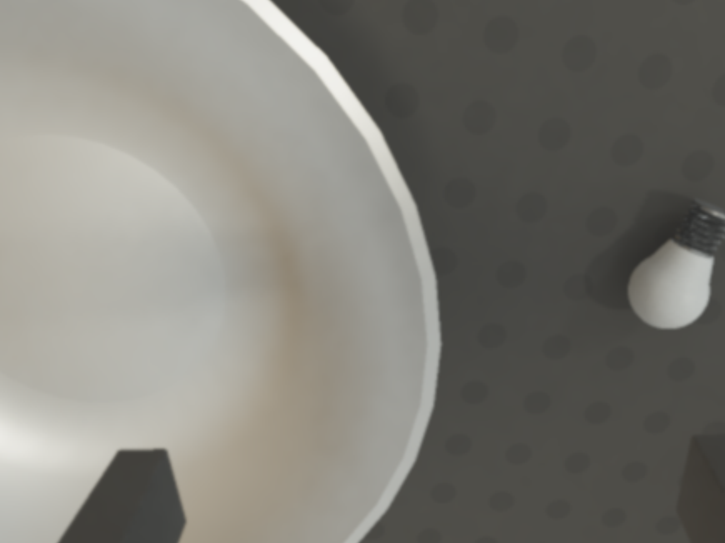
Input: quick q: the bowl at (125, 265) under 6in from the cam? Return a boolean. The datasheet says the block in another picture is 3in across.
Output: False
